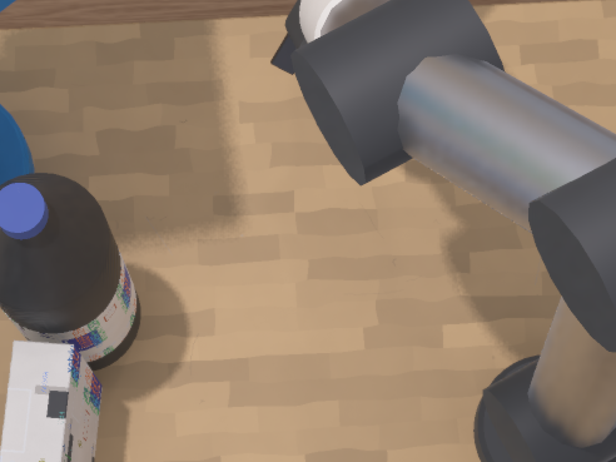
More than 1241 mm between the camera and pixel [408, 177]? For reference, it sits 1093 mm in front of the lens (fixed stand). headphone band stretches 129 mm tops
No
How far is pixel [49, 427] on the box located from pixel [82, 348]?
It comes to 88 mm.
